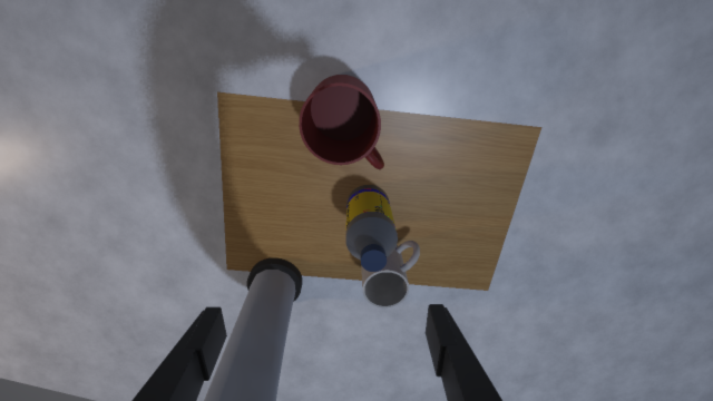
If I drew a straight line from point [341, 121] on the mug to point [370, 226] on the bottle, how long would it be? roughly 6.2 in
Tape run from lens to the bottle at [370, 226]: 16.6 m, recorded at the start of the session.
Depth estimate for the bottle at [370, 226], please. 16.6 m can't be right. It looks like about 16.6 in.
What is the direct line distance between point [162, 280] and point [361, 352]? roughly 15 in
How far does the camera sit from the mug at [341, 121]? roughly 19 in
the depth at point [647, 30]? roughly 17.5 in
